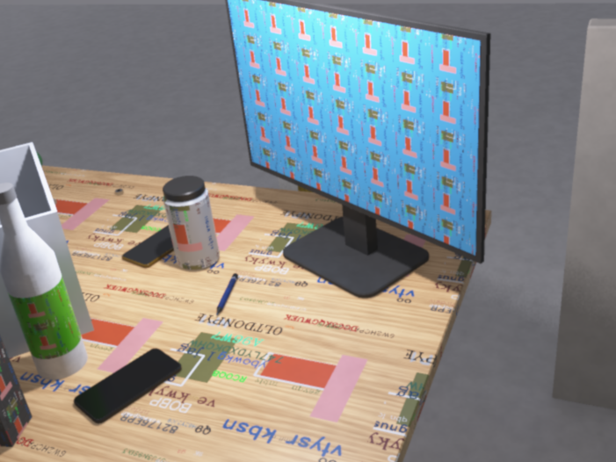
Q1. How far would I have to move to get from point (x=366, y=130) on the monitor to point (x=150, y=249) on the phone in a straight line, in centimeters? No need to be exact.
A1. 49 centimetres

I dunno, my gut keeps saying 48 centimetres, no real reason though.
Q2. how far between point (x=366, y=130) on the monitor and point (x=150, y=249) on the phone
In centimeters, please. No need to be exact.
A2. 49 centimetres

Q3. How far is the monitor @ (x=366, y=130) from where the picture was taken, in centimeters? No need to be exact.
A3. 114 centimetres

